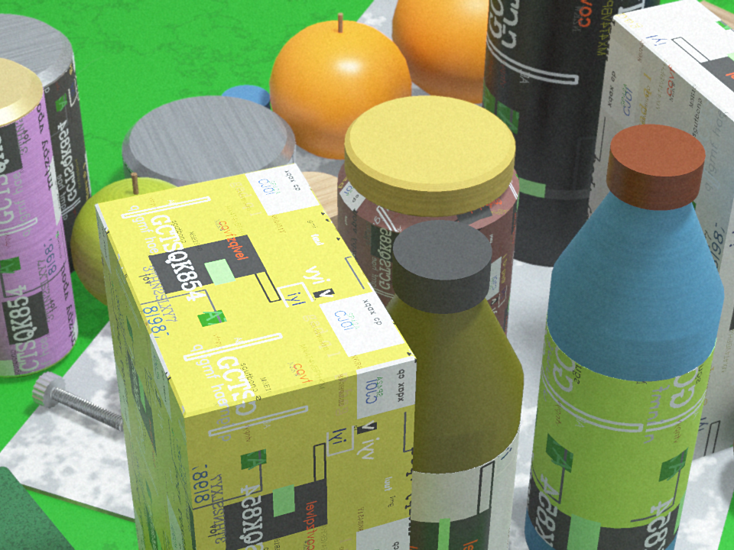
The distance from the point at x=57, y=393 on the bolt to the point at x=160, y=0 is 36.9 centimeters.
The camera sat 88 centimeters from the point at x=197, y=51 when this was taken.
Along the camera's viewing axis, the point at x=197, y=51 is 88 centimeters out.
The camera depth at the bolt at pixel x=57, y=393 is 63.3 centimeters.
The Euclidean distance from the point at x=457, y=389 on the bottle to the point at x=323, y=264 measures 6.1 centimeters.
